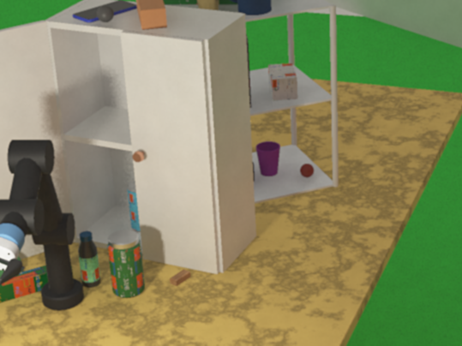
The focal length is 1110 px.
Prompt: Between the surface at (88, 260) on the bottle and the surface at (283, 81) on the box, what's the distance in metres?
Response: 0.73 m

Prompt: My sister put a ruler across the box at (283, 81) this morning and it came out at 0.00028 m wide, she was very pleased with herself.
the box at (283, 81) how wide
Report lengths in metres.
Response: Roughly 0.07 m. The 0.00028 m figure must have the wrong number or unit.

